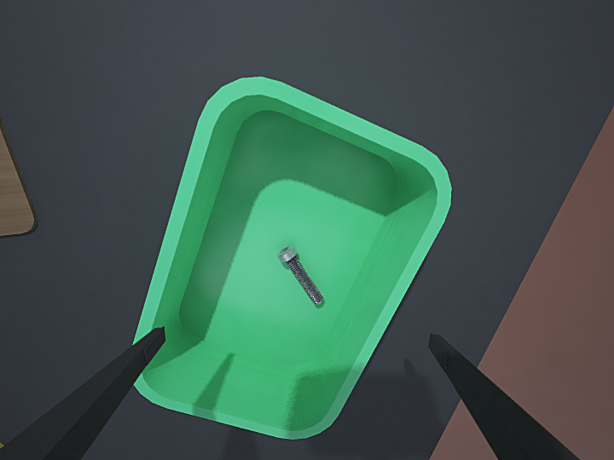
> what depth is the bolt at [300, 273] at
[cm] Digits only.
18.3
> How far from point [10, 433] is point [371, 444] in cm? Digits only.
28.4
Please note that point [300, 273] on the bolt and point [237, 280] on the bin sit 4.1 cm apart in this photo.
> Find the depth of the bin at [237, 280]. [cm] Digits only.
18
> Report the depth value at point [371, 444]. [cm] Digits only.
22.7
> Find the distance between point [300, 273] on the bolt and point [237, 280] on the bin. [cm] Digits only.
4.1
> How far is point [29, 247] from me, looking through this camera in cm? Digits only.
17.1
